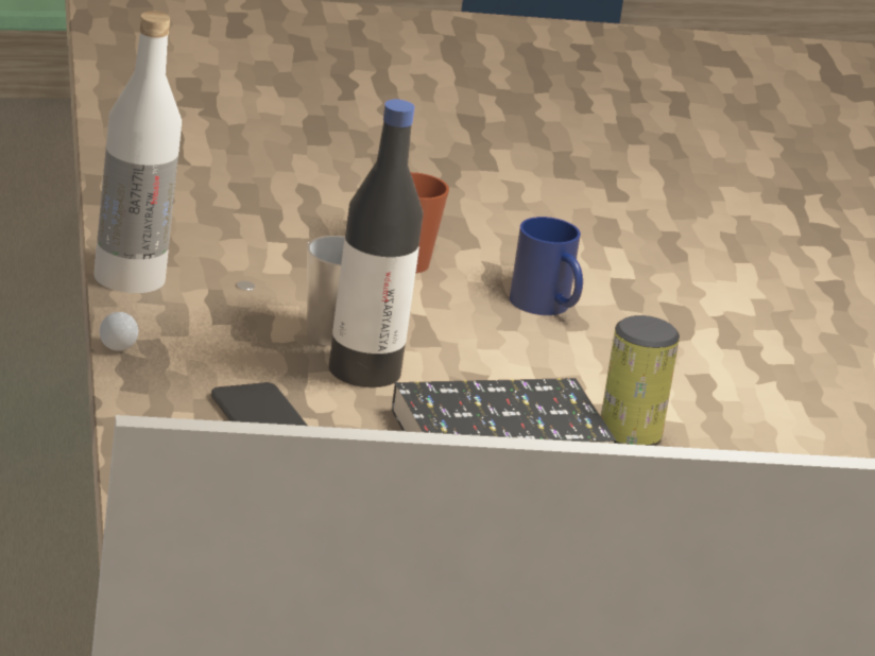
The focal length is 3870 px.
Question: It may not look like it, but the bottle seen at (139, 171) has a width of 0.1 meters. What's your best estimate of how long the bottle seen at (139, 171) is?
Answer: 0.42 meters

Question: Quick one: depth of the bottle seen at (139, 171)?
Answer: 5.46 meters

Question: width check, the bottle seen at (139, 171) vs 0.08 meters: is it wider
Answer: yes

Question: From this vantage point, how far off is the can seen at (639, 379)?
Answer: 5.27 meters

